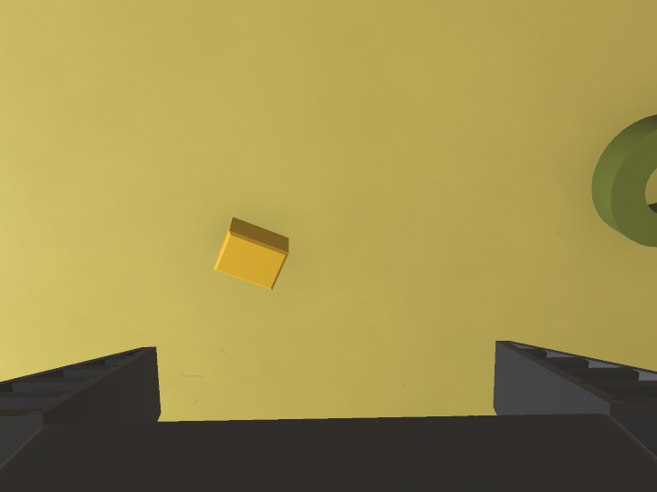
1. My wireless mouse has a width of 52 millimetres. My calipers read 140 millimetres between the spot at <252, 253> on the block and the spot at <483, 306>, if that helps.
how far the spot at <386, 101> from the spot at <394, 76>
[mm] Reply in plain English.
The distance from the spot at <386, 101> to the spot at <394, 76> is 13 millimetres.
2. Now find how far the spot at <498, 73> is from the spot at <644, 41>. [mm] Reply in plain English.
The Euclidean distance from the spot at <644, 41> to the spot at <498, 73> measures 73 millimetres.
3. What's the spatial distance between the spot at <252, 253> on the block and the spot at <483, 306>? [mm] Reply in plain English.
Measured point to point, the spot at <252, 253> on the block and the spot at <483, 306> are 140 millimetres apart.
